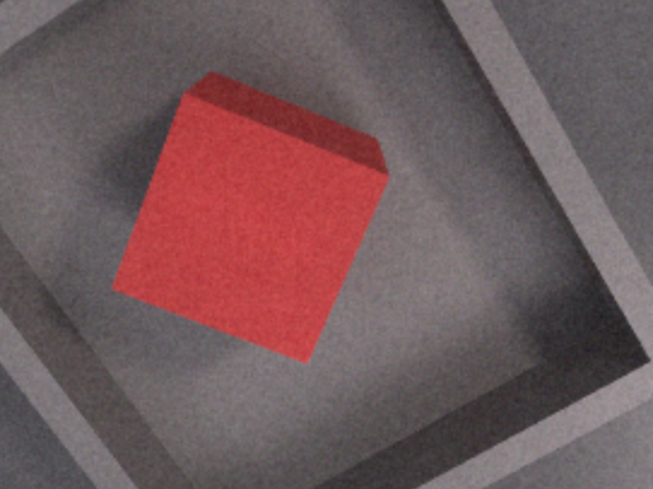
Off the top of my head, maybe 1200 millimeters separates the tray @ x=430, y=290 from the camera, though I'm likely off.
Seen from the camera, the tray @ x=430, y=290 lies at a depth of 198 millimeters.
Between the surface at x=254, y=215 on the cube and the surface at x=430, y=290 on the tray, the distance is 58 millimeters.
